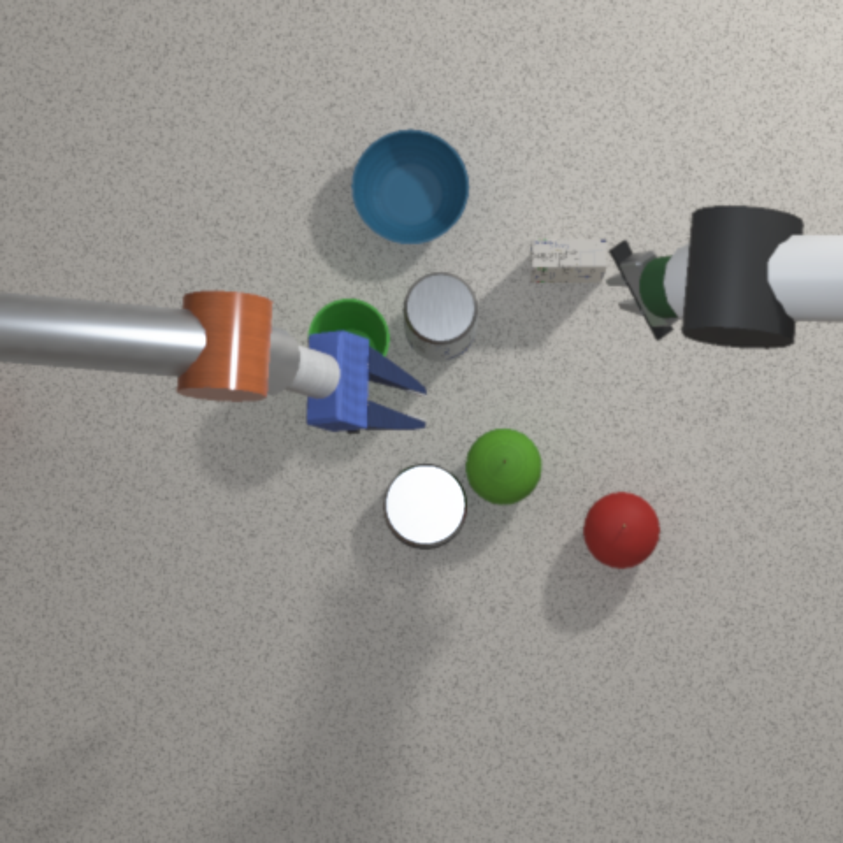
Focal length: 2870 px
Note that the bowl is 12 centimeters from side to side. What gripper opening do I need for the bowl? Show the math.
Real span = 12.0 cm (from the question)
There's nothing to calculate: the width is 12.0 cm.
